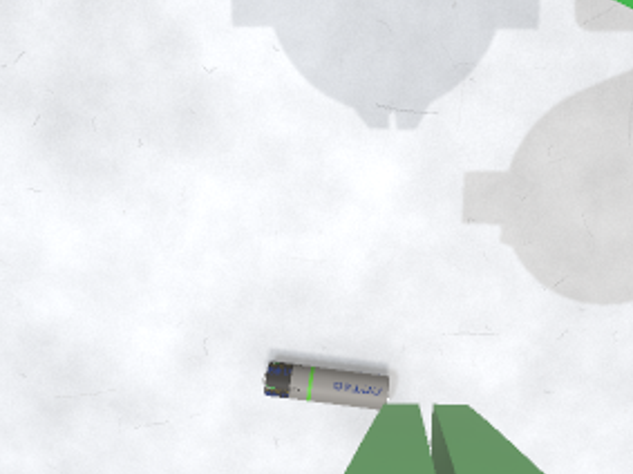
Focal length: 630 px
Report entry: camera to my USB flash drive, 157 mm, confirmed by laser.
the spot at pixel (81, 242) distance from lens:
264 mm.
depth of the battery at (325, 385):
252 mm.
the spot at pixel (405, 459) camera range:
91 mm.
